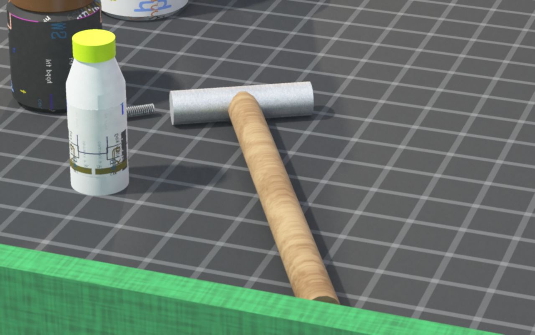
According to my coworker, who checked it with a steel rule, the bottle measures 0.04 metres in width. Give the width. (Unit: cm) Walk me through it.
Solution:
Physical size = 4.0 cm (your figure)
No estimate is needed, so the answer is 4.0 cm.
